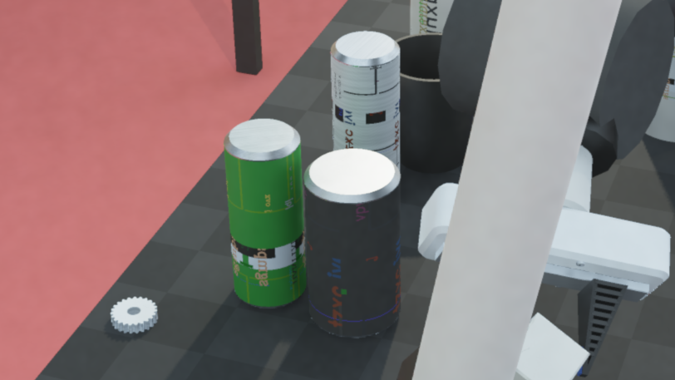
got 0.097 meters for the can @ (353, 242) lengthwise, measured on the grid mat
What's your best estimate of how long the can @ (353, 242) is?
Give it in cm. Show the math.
Physical size: about 9.7 cm, as given
Answer: 9.7 cm
